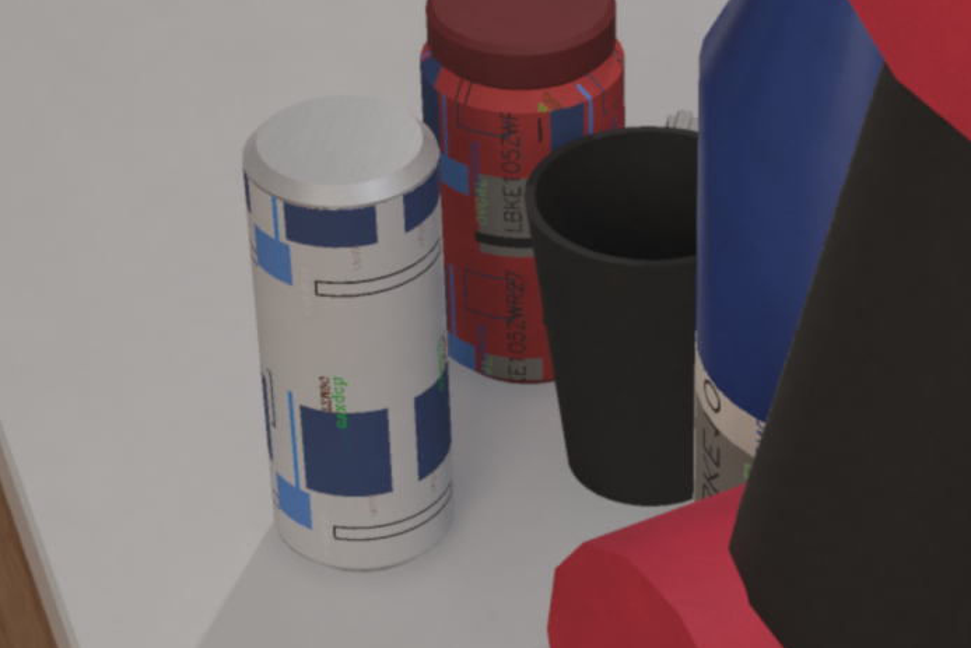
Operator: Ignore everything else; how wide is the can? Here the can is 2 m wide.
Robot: I think there's been a mix-up: it looks like 2in, not 2 m.
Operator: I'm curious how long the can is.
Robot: ~5.5in
